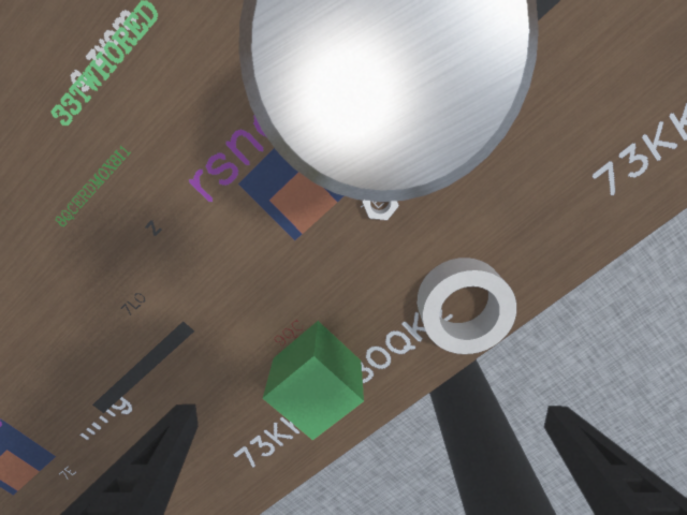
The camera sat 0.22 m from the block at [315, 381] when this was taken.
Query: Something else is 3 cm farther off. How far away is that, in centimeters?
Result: 25
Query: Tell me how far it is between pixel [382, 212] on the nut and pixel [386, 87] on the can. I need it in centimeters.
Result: 11.8
